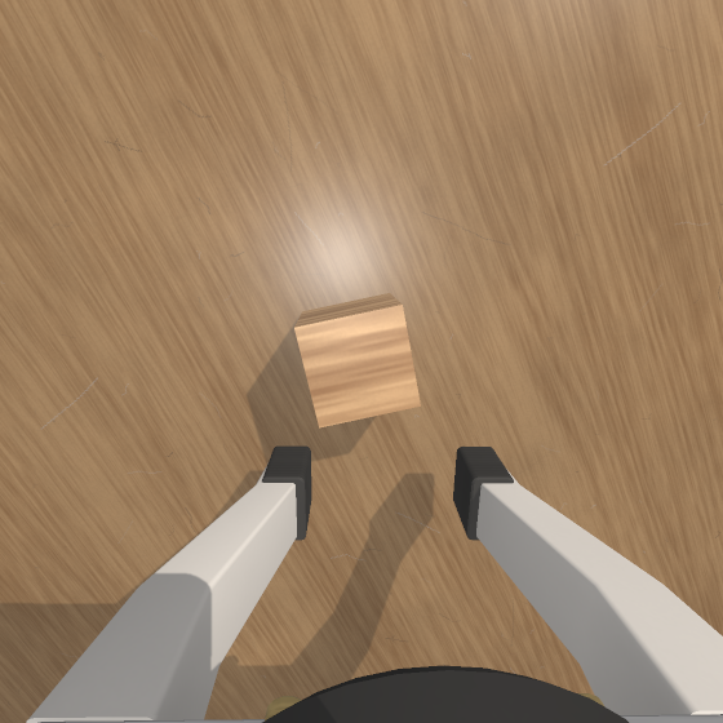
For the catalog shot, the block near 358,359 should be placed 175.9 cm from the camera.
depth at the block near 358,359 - 11.5 cm
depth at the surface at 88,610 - 16.4 cm
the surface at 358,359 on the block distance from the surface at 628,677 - 8.1 cm
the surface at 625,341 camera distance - 14.8 cm
